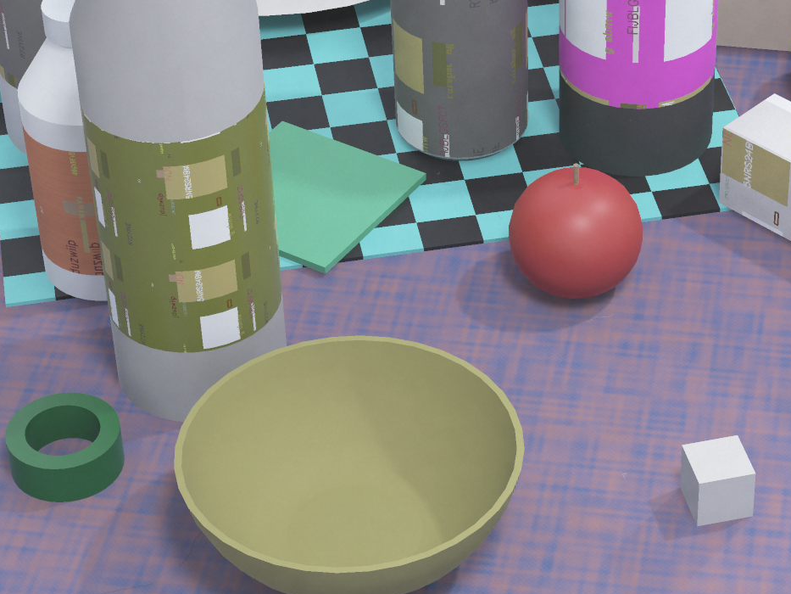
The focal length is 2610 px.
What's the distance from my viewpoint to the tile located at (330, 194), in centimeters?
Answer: 125.7
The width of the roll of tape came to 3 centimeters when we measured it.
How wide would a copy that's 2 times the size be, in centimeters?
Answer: 6
